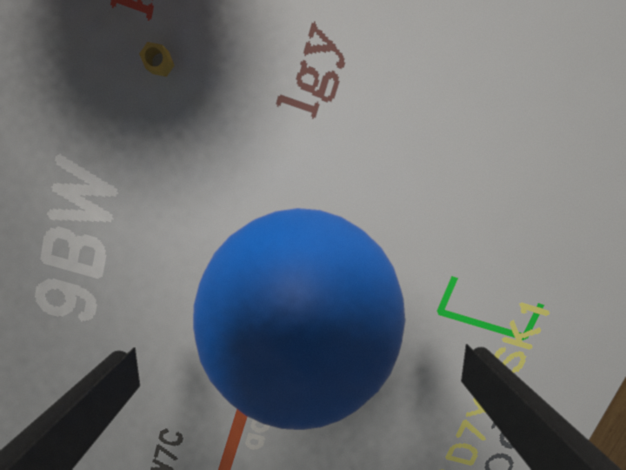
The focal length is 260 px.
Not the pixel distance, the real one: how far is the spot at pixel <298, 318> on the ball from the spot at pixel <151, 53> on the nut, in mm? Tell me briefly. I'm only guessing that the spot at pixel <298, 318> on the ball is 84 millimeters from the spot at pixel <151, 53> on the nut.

Estimated: 117 millimeters.

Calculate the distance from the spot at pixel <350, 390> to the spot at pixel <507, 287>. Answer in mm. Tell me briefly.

roughly 106 millimeters

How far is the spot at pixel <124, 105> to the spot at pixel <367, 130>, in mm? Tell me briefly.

About 101 millimeters apart.

